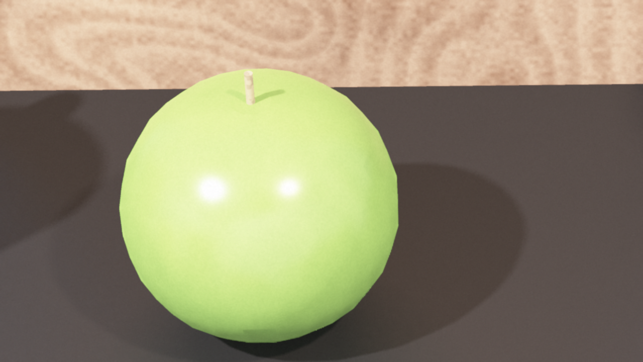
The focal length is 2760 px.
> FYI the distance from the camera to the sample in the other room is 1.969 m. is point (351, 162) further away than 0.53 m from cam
Yep
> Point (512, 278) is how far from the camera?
0.834 m
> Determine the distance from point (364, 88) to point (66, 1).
0.103 m
